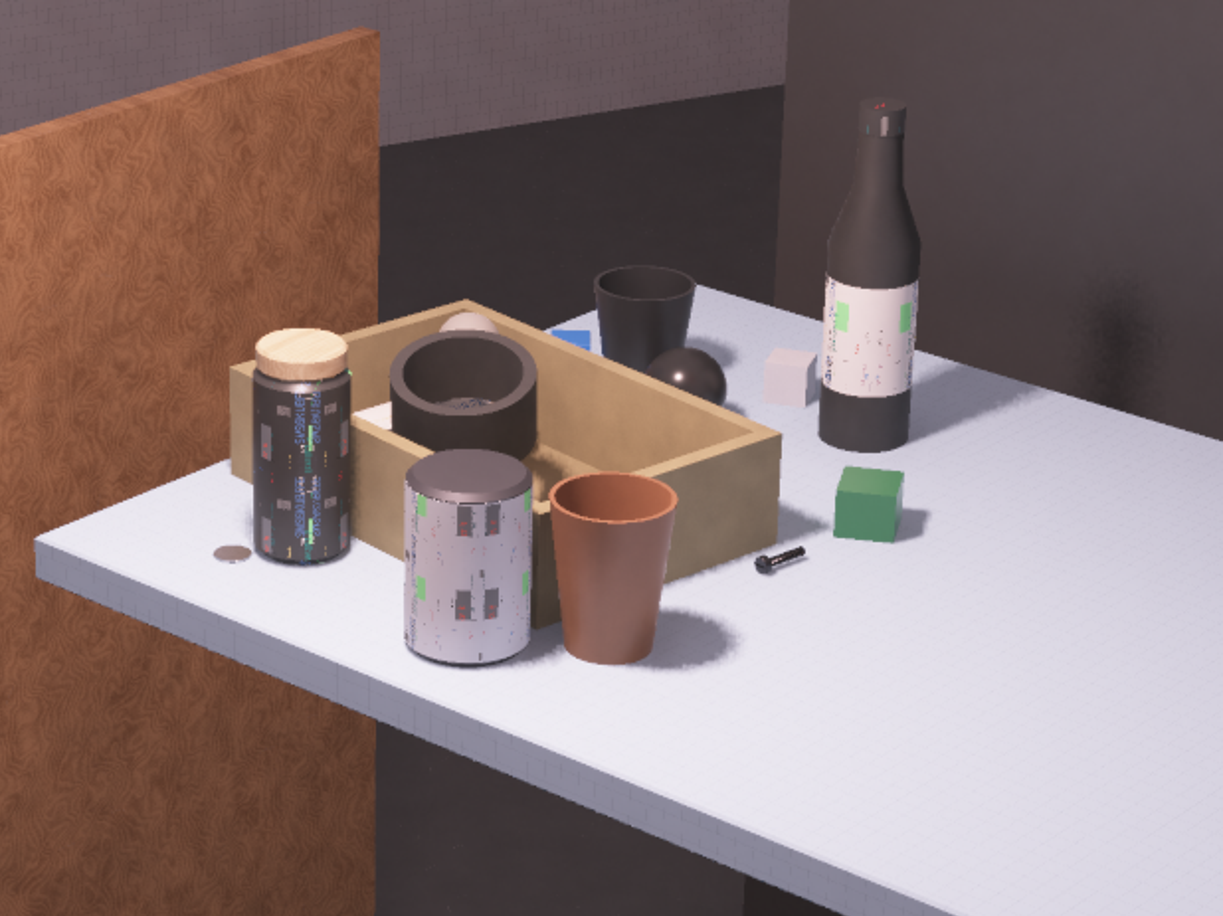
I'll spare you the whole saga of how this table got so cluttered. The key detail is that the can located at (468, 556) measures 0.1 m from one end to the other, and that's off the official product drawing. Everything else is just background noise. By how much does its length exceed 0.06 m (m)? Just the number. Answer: 0.04
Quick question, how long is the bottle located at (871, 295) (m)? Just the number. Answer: 0.19
